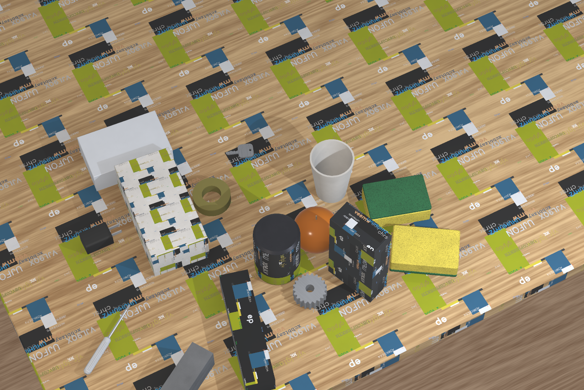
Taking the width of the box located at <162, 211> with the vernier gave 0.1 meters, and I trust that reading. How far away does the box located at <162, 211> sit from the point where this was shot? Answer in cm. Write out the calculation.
True span = 10.0 cm (as stated)
Edges: (133, 222), (190, 199)
Apparent span = √((190 − 133)² + (222 − 199)²) = 61 px
Focal length ≈ 1460 px
Depth = focal length × true span ÷ apparent span = 1460 × 10.0 ÷ 61 = 239.3 cm
